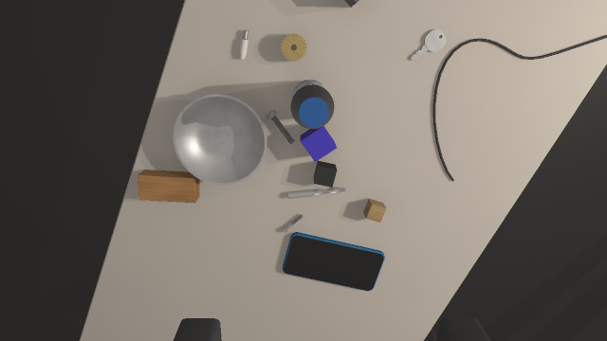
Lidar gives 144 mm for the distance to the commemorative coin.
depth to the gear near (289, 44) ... 435 mm
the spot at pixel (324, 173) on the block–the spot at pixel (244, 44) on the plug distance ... 189 mm
